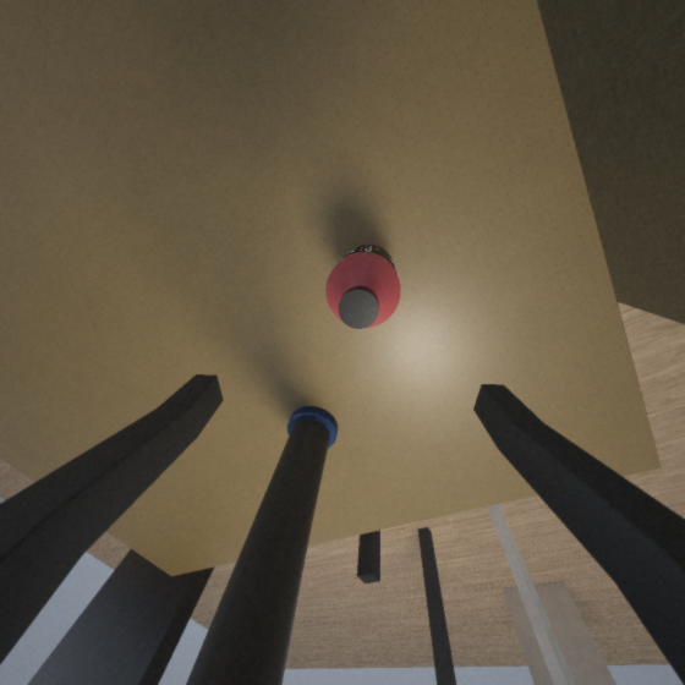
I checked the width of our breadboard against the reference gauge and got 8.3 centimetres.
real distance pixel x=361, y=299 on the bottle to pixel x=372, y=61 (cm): 25
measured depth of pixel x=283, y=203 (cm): 31
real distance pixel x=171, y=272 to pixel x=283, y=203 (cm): 20
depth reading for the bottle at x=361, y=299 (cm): 18
